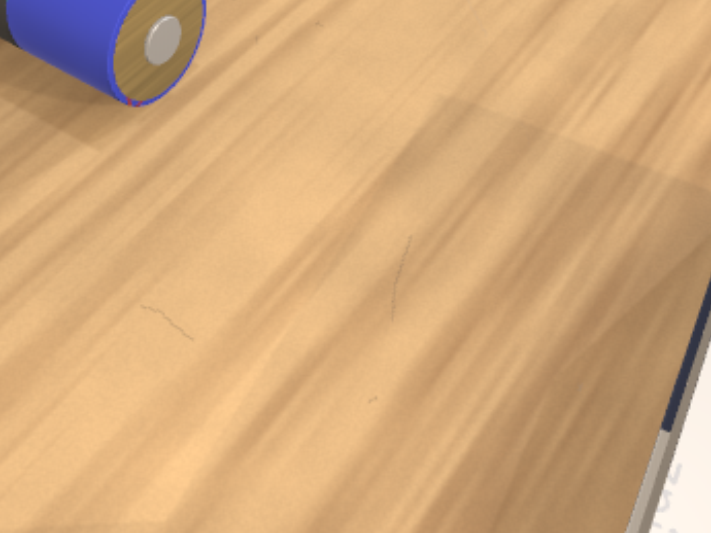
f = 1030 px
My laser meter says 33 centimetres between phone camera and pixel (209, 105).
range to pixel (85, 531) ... 24.5 centimetres
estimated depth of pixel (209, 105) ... 33 centimetres
